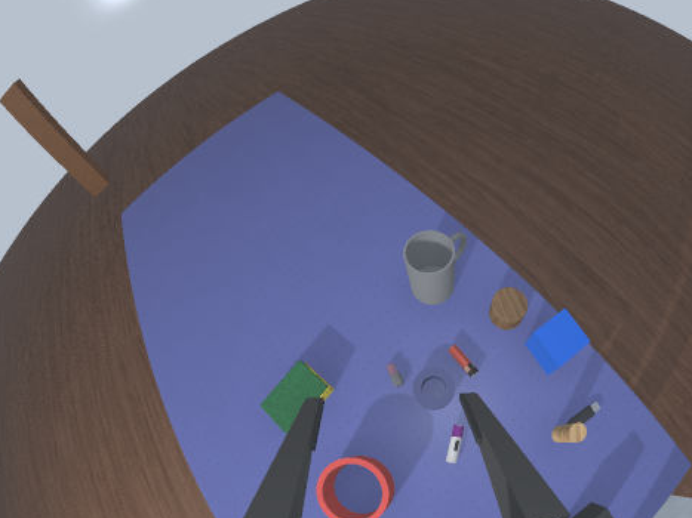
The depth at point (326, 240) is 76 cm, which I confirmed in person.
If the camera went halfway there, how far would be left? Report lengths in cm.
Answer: 38 cm
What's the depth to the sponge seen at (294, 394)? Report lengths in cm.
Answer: 55.6 cm
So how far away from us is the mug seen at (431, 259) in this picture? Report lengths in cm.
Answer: 62.8 cm
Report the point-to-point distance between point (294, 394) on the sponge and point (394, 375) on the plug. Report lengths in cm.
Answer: 18.2 cm
